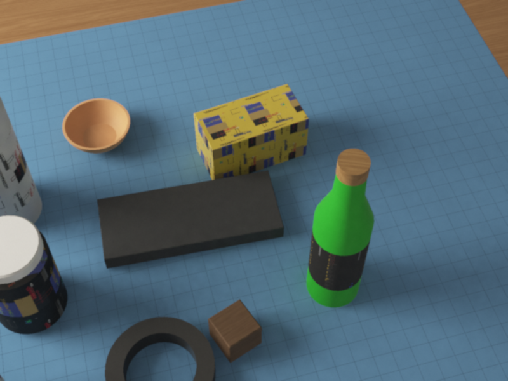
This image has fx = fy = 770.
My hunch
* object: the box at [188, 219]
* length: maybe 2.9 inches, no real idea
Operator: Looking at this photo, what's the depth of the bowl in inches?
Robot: 40 inches.
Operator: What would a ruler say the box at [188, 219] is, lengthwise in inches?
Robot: 8.2 inches.
